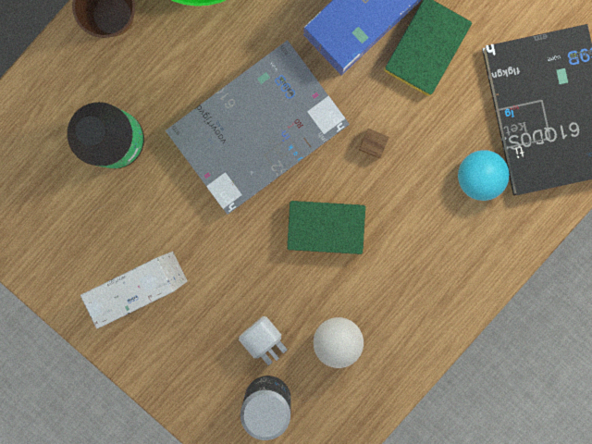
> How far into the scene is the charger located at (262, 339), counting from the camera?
1.6 m
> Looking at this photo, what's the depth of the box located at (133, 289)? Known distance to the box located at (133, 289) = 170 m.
It looks closer to 1.44 m, so I'd double-check that 170 m.
